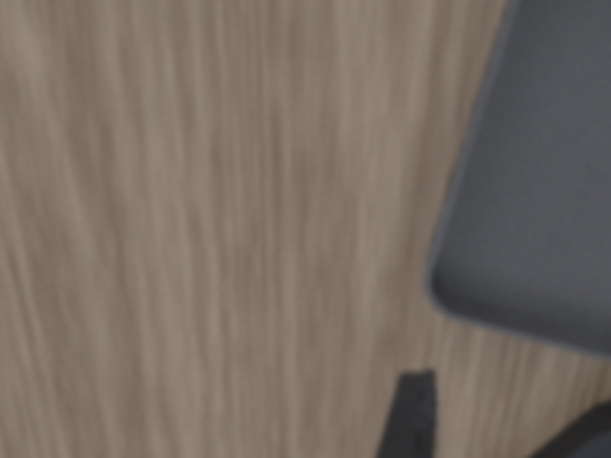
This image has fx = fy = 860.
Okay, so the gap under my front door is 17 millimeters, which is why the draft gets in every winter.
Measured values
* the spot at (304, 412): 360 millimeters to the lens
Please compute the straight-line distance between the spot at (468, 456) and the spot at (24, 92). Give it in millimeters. 217
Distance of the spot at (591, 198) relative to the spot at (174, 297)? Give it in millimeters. 162
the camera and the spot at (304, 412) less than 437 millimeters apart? Yes
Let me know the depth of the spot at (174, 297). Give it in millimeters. 342
